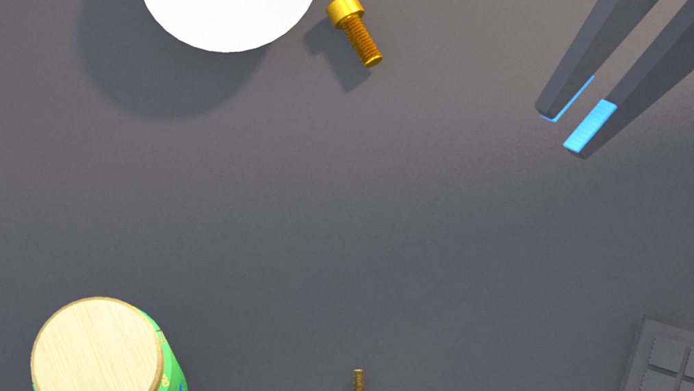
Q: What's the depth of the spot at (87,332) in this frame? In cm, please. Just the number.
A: 94.8
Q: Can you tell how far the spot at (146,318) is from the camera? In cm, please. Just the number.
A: 95.1
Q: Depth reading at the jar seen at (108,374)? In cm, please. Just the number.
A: 94.2
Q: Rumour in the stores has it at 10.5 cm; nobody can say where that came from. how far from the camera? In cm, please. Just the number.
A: 94.2
